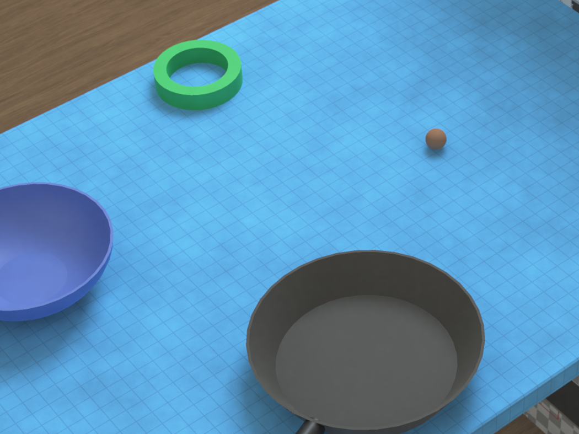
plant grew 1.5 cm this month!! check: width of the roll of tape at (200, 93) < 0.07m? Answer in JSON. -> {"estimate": false}
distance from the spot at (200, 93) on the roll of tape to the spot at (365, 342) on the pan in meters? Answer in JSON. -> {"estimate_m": 0.43}
